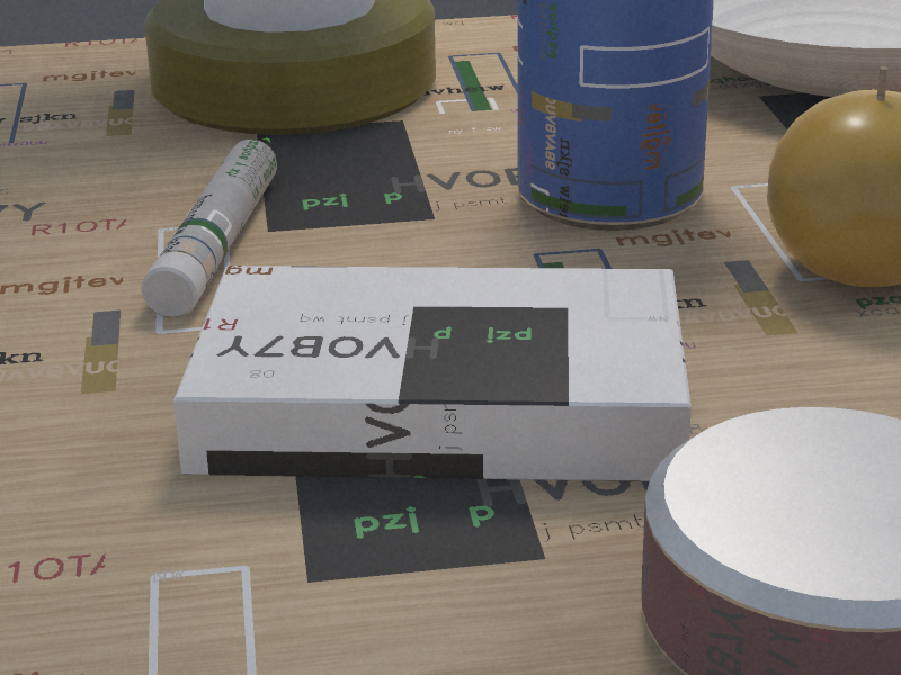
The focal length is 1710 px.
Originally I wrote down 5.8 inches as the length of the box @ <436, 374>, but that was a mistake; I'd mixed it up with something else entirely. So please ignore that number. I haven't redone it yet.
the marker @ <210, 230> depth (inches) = 21.9
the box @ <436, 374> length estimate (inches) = 5.3
